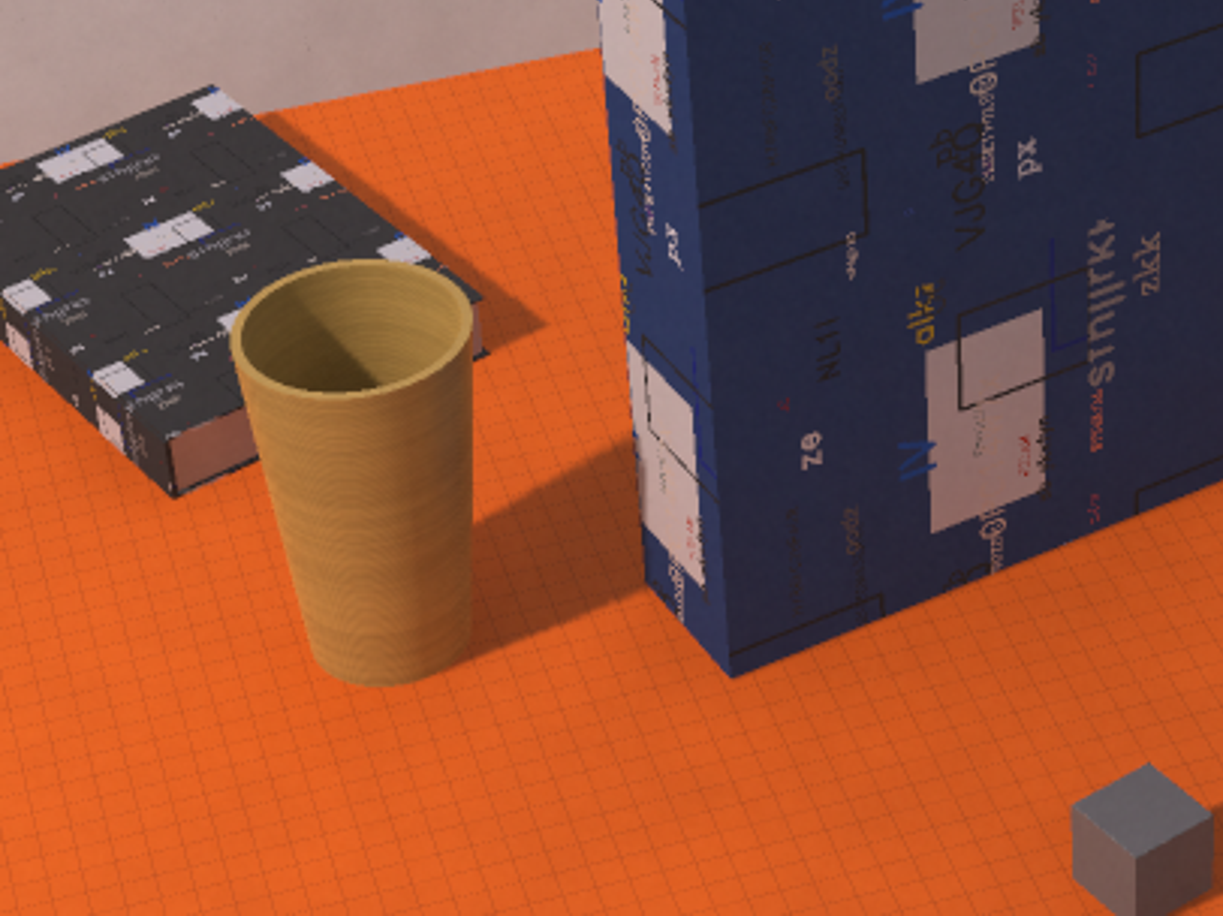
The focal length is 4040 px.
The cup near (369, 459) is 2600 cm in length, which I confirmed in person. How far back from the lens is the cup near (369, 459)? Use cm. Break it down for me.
2600 cm can't be right, so I'll go by the picture.
Physical span ≈ 12.4 cm
Edges: (350, 260), (350, 682)
Apparent span = 682 - 260 = 422 px
Distance from the camera = focal length × physical span / apparent span = 4040 × 12.4 / 422 = 118.7 cm
